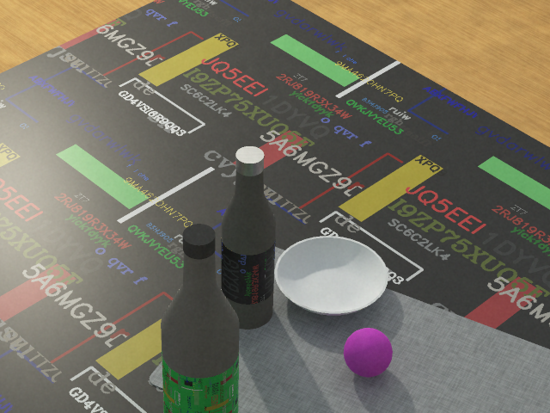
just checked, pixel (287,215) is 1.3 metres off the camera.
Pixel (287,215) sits 1.3 metres from the camera.
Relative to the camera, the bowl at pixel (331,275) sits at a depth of 1.23 metres.
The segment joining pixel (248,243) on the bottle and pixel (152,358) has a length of 0.13 metres.
